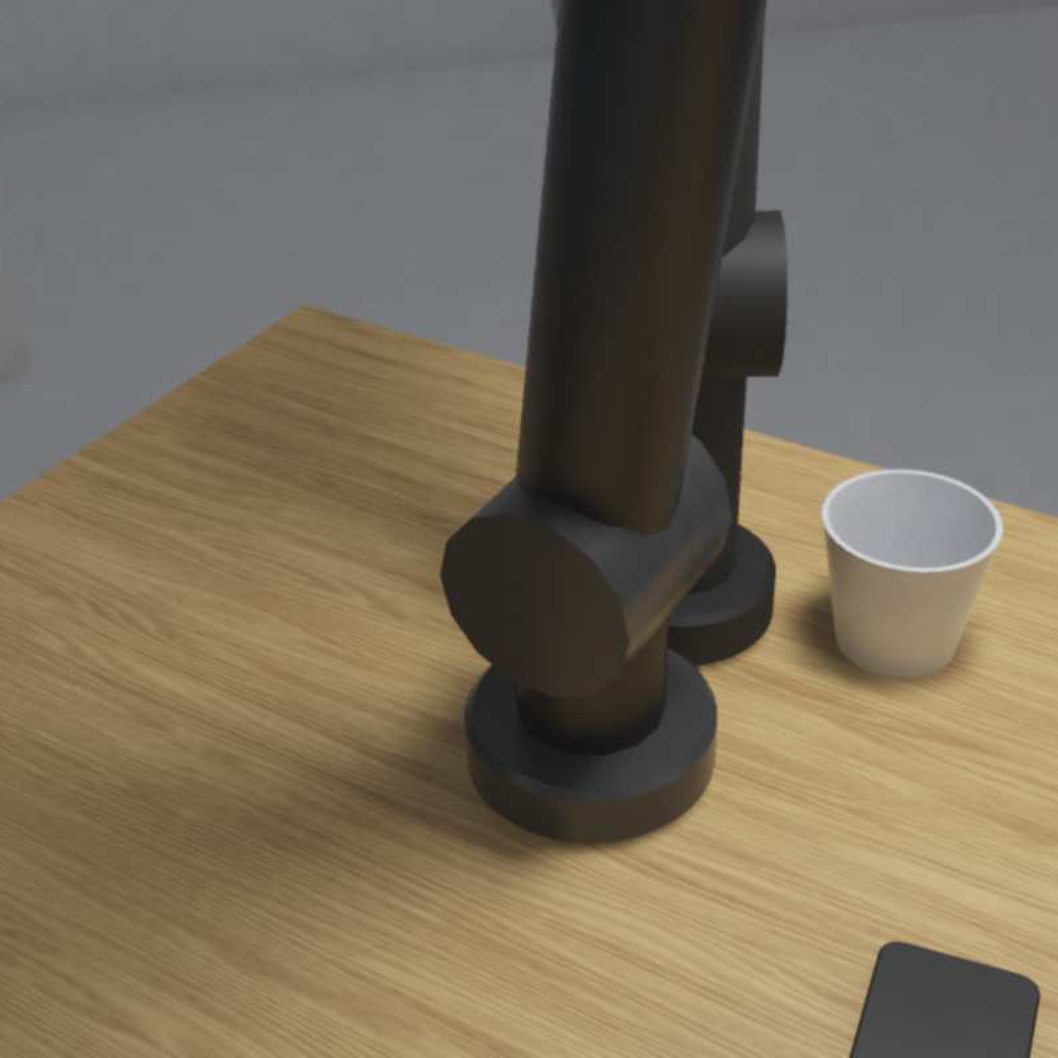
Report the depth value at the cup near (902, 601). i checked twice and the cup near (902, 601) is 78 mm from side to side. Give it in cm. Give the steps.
Actual span ≈ 7.8 cm (your figure)
Endpoints: (829, 573), (985, 573)
Span in pixels = 985 − 829 = 156 px
Focal length ≈ 1590 px
Depth = focal length × actual span / span in pixels = 1590 × 7.8 / 156 = 79.5 cm
